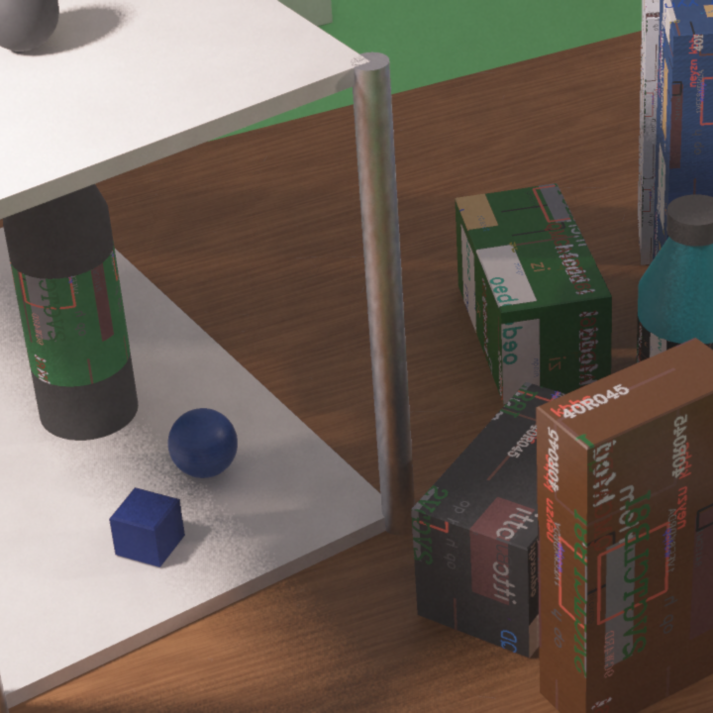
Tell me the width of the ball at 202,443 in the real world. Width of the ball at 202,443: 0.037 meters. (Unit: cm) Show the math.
Real size = 3.7 cm (from the question)
Answer: 3.7 cm
